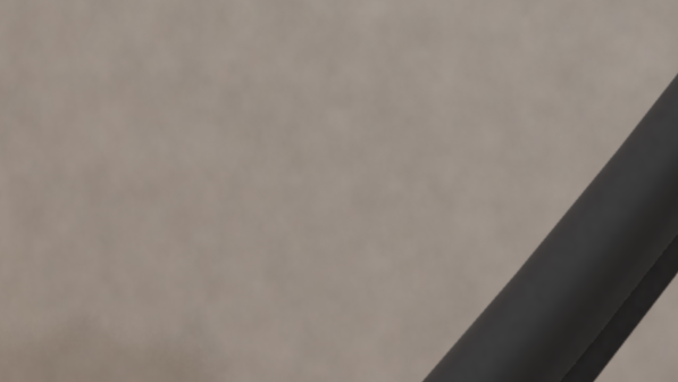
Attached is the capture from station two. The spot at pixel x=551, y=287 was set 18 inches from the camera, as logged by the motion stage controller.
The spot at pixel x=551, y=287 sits 18 inches from the camera.
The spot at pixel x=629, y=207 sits 18.5 inches from the camera.
